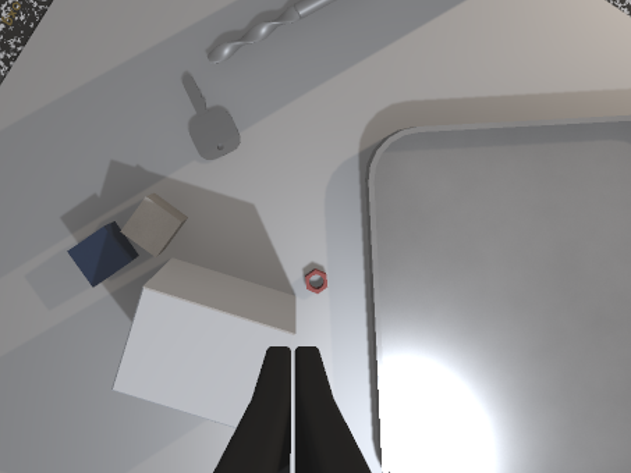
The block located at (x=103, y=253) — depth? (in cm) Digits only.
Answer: 41.9
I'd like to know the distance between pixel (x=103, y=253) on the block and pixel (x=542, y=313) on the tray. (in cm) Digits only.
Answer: 26.5
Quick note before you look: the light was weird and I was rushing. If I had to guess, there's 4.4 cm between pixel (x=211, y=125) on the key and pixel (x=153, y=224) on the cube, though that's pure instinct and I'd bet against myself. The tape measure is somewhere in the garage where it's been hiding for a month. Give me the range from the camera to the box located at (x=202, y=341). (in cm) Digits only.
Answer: 36.5
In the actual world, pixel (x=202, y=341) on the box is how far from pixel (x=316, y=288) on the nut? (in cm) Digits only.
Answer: 10.1
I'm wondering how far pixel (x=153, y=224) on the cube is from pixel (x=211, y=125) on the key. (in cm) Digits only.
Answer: 6.8
